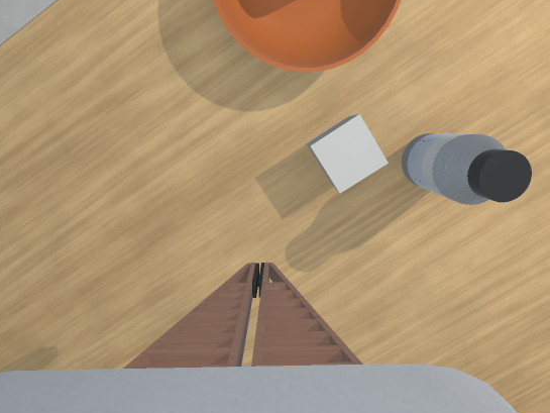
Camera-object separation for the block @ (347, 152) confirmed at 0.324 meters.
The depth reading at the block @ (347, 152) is 0.324 meters.
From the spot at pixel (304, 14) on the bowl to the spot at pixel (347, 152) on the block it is 0.146 meters.
